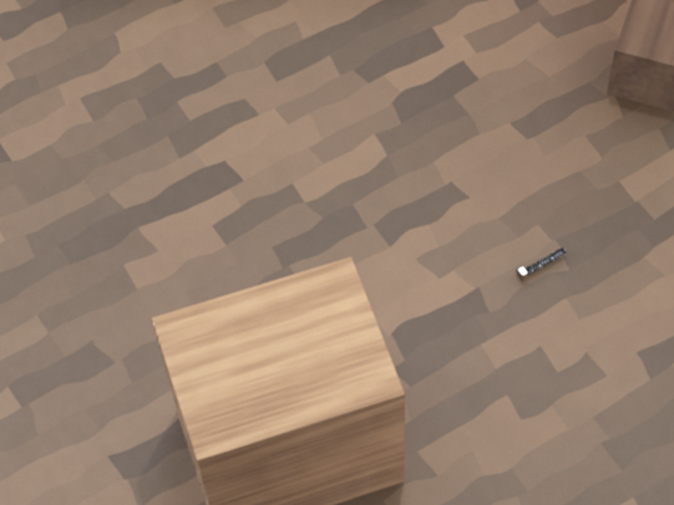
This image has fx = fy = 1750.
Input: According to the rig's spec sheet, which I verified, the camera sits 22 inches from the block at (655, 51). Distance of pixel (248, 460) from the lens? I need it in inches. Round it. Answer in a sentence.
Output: The depth at pixel (248, 460) is 18 inches.
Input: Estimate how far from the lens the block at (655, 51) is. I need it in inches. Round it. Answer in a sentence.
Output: The range from the camera to the block at (655, 51) is 22 inches.
